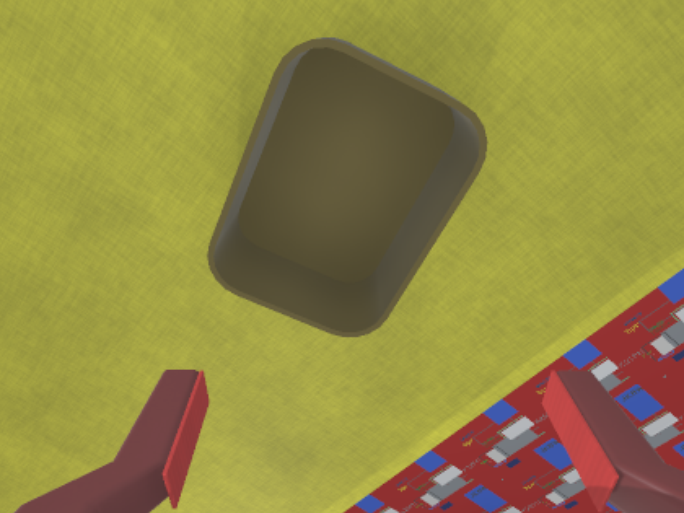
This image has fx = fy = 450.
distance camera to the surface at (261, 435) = 11.4 inches.
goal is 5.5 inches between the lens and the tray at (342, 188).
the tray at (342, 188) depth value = 8.4 inches.
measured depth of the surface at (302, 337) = 10.1 inches.
